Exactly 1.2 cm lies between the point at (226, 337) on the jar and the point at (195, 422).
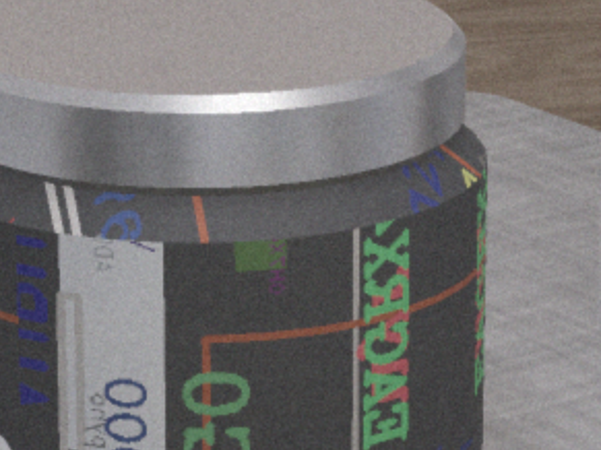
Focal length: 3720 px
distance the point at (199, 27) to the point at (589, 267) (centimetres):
20.2
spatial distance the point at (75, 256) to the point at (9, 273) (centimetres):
1.1
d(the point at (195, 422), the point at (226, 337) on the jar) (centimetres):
1.2
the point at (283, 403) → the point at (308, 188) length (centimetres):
2.8
